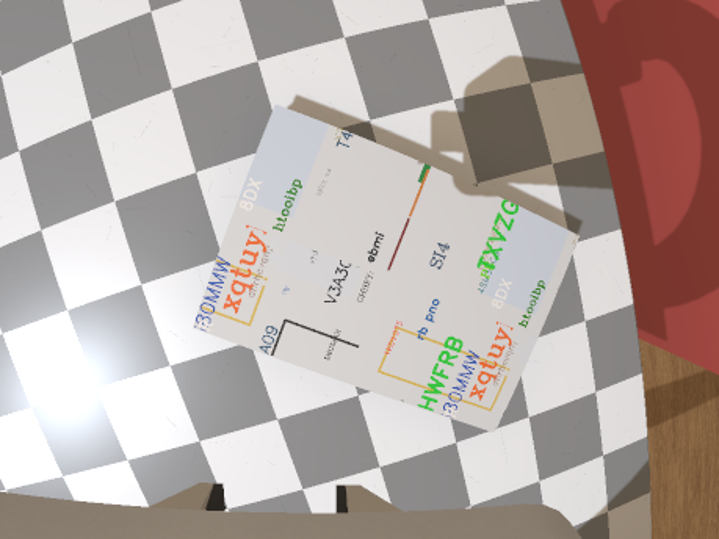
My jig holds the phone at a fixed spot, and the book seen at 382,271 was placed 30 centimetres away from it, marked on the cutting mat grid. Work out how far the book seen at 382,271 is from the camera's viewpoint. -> 30 centimetres
